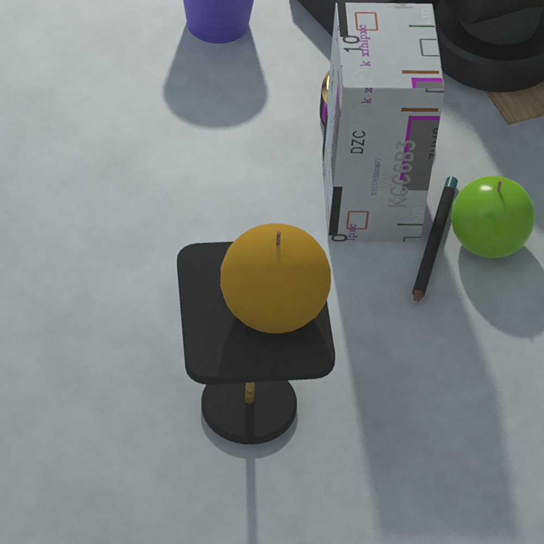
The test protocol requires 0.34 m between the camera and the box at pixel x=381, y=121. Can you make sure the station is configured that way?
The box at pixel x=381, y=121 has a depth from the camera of 1.184 m.
